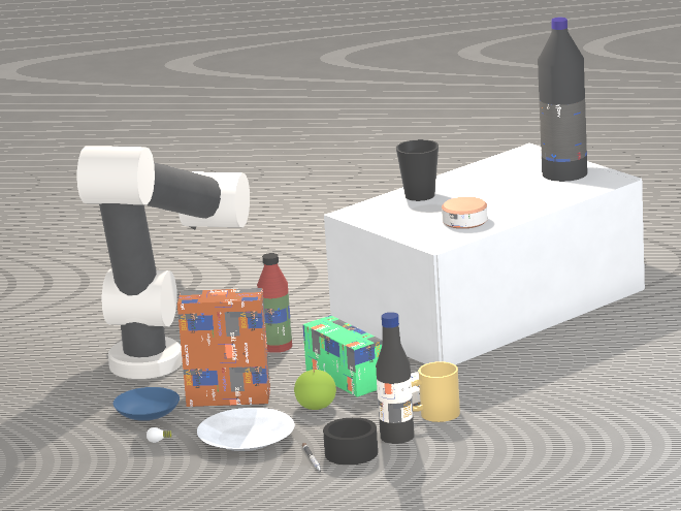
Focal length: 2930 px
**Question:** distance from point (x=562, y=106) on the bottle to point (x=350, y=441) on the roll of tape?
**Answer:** 0.91 m

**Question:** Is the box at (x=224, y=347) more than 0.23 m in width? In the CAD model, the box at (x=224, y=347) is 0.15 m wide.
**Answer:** No

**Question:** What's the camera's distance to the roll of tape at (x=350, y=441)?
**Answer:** 4.92 m

